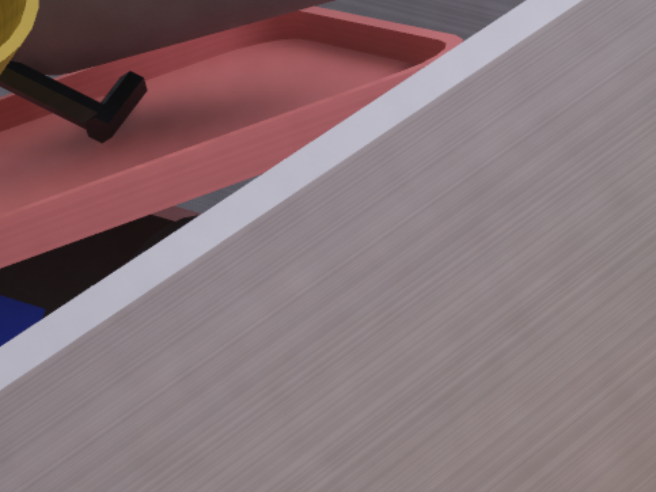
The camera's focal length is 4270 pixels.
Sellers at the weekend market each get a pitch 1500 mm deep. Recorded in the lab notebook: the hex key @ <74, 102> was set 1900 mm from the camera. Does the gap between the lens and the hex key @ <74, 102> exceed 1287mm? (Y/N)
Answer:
Y.
